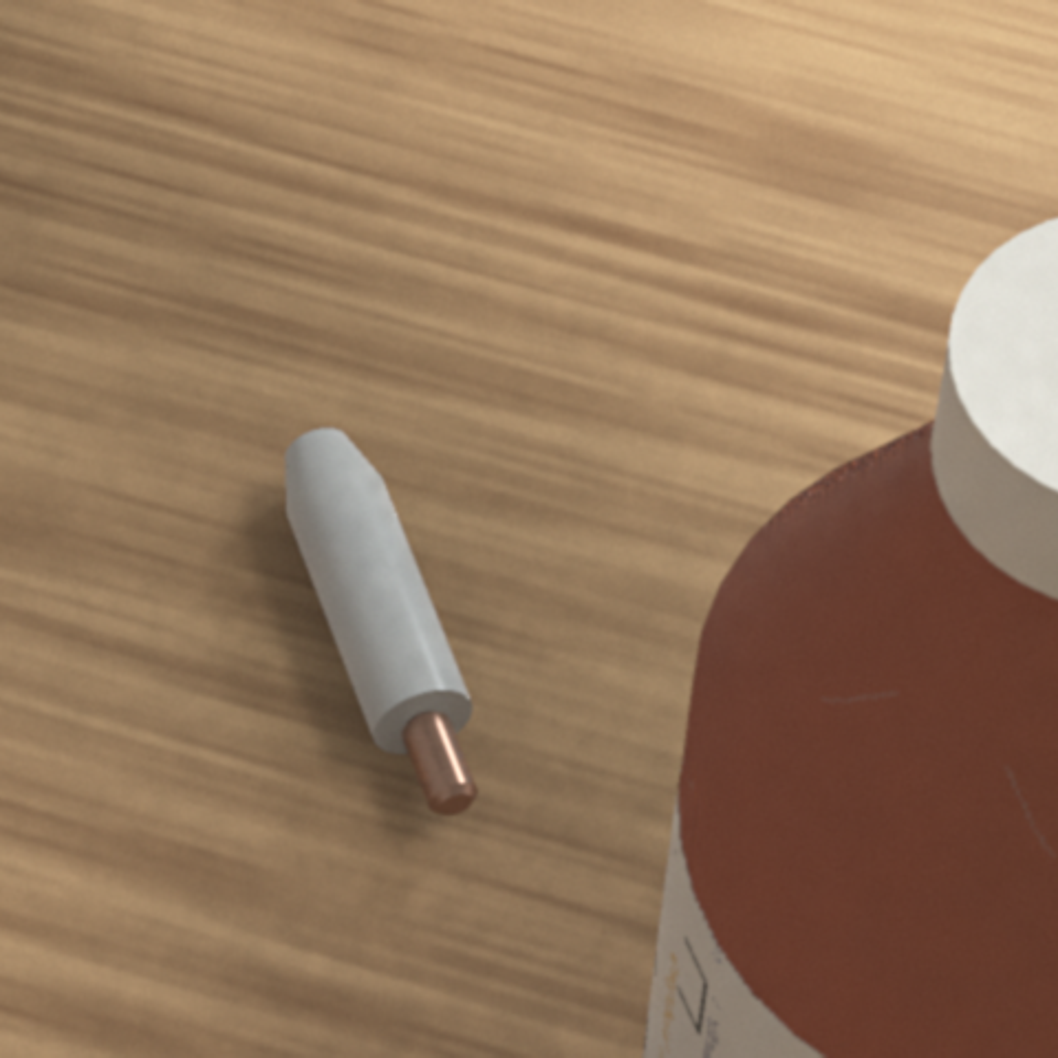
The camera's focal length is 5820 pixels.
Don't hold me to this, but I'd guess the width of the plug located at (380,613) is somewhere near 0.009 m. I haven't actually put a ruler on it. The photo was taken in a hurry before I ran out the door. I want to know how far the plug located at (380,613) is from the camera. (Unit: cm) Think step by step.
Actual size ≈ 1.1 cm
Edges: (338, 640), (430, 604)
Apparent size = √((430 − 338)² + (640 − 604)²) = 99 px
Distance = focal length × actual size ÷ apparent size = 5820 × 1.1 ÷ 99 = 64.7 cm
